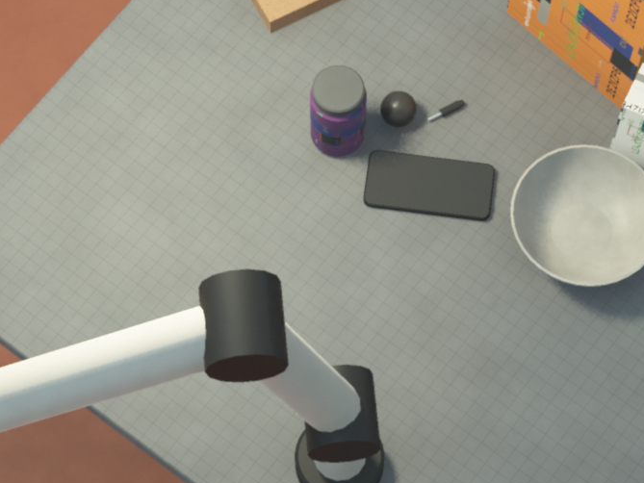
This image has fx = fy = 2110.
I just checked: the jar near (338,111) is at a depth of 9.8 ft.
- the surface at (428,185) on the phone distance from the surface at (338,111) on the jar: 0.7 ft
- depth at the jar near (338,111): 9.8 ft
